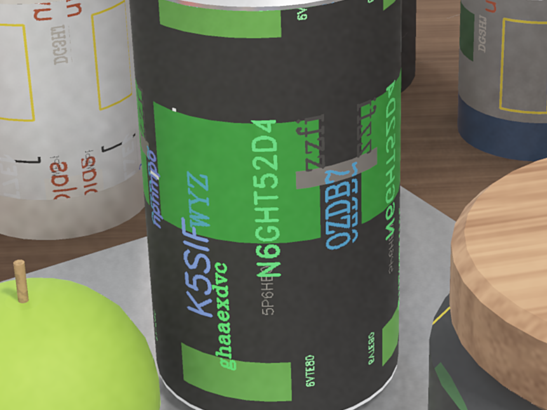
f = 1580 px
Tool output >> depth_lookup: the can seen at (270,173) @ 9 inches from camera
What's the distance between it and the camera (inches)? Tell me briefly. Along the camera's viewing axis, the can seen at (270,173) is 9 inches out.
